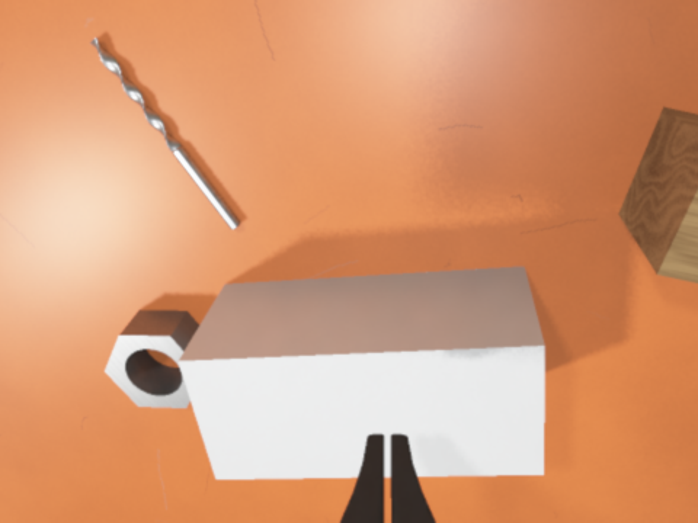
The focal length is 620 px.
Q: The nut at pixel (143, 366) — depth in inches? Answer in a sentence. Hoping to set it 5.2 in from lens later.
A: In camera coordinates, the nut at pixel (143, 366) has a depth of 7.5 in.
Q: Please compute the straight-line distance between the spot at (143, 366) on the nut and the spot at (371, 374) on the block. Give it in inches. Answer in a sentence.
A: Measured point to point, the spot at (143, 366) on the nut and the spot at (371, 374) on the block are 3.3 in apart.
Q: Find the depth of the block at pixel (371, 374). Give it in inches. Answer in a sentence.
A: Seen from the camera, the block at pixel (371, 374) lies at a depth of 5.6 in.
